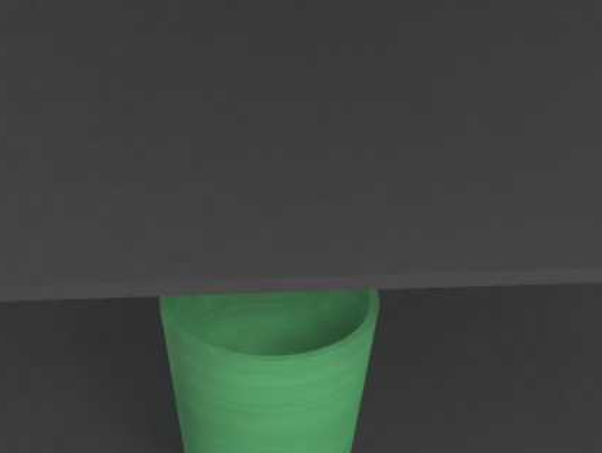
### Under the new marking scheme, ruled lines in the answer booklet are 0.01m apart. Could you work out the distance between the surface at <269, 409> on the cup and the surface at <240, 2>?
0.14m.

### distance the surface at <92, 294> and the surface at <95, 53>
0.14m.

